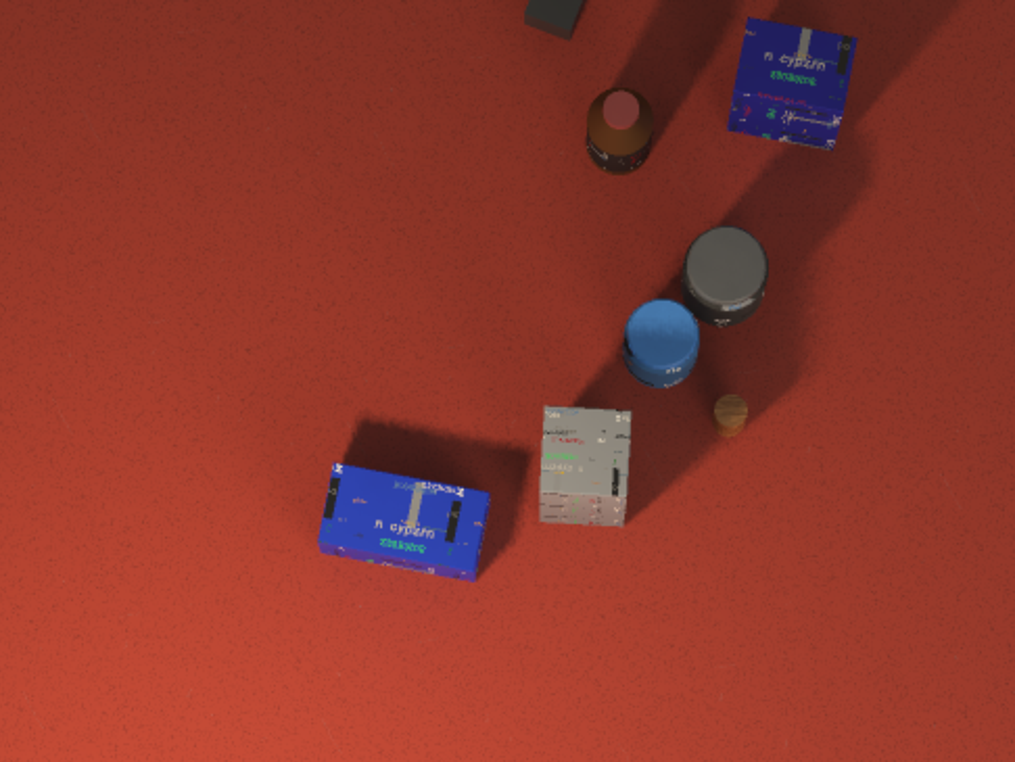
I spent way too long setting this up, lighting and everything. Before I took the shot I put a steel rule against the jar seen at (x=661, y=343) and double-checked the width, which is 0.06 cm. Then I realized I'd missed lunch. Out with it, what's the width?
It looks closer to 0.06 meters, so I'd double-check that 0.06 cm.
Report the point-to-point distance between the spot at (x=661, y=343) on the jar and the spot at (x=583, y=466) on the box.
0.16 meters
